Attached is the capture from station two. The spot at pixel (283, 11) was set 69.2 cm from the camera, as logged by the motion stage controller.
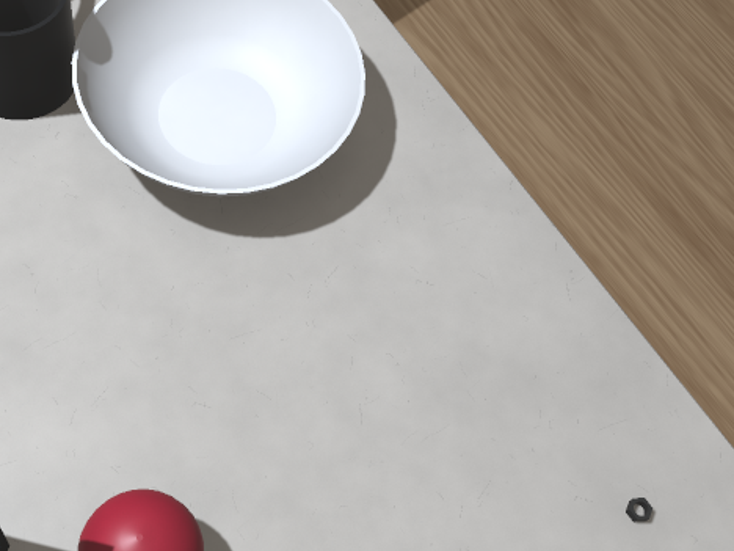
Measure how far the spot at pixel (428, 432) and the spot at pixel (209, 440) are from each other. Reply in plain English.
12 cm
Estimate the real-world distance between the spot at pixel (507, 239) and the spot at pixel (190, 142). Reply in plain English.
It comes to 20.1 cm.
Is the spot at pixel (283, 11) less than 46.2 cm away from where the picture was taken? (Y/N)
N
